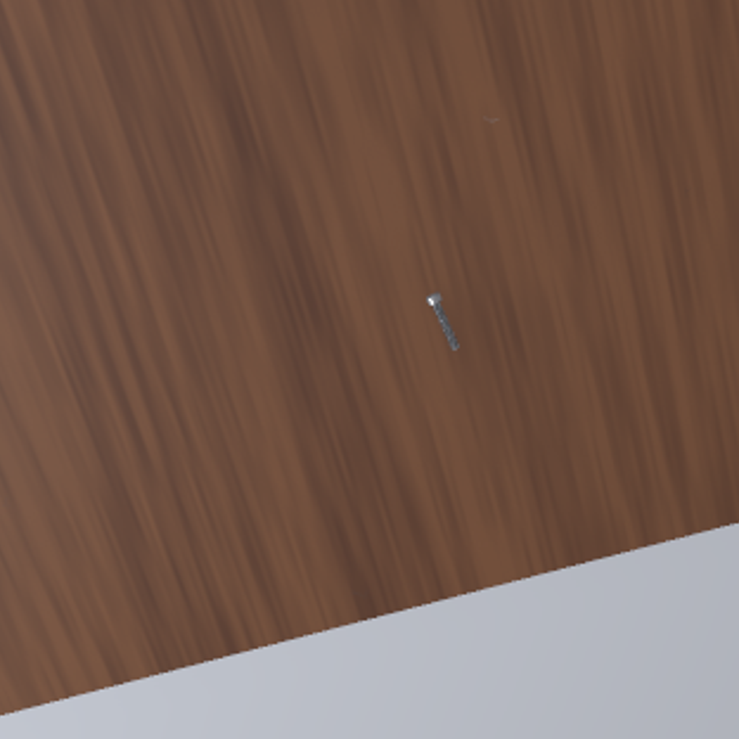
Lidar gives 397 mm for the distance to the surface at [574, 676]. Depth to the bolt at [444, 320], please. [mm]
358 mm.
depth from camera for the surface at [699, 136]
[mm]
Depth: 347 mm.
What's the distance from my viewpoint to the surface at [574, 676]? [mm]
It's 397 mm, as stated.
